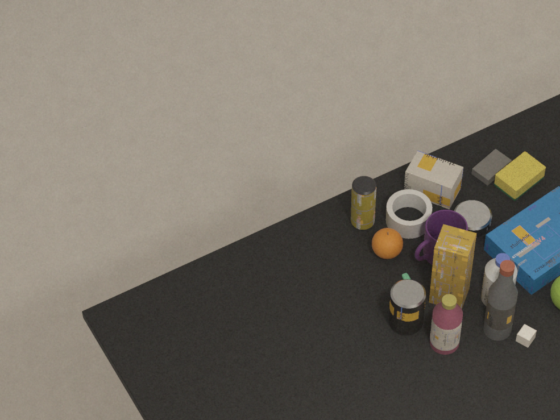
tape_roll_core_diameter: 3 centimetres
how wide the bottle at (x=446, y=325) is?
Somewhere near 6 centimetres.

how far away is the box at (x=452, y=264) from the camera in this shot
It's 344 centimetres away.

